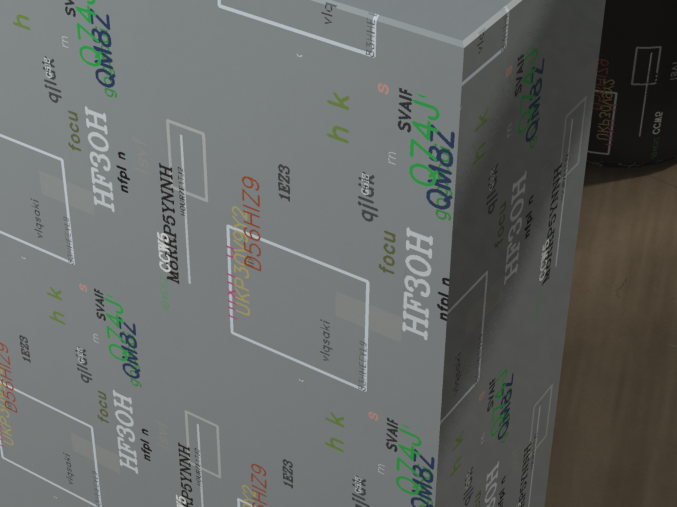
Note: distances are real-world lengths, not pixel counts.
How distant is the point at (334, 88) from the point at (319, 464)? around 97 mm
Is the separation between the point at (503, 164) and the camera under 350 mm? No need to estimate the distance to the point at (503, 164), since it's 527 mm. no
